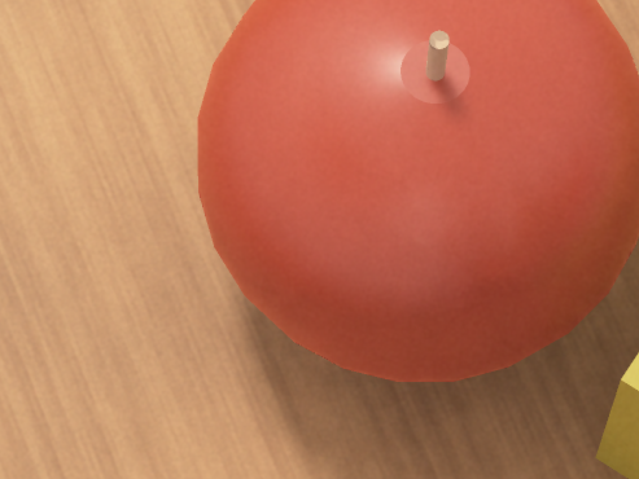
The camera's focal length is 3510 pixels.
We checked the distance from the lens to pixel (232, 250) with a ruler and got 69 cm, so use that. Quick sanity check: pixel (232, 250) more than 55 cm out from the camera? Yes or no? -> Yes
